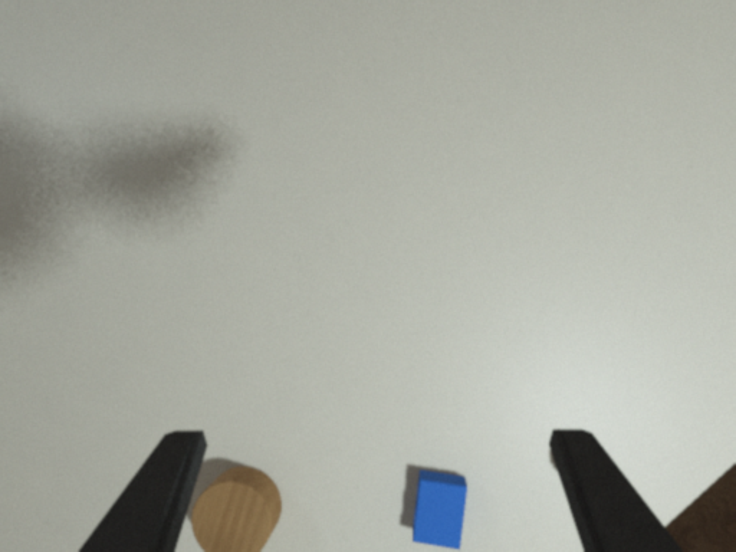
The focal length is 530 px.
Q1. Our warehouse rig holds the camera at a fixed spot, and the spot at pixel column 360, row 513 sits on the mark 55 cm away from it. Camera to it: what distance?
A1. 55 cm

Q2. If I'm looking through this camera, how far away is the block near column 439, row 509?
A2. 51.4 cm

